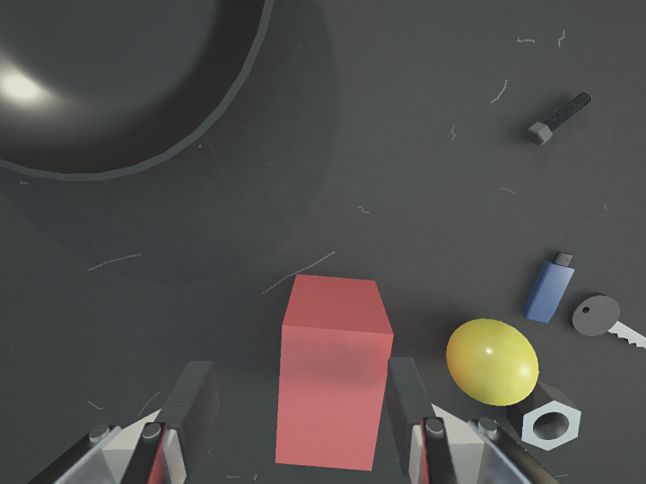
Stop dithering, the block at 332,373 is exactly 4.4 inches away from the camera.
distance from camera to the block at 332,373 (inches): 4.4
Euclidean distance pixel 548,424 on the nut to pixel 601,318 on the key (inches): 2.5
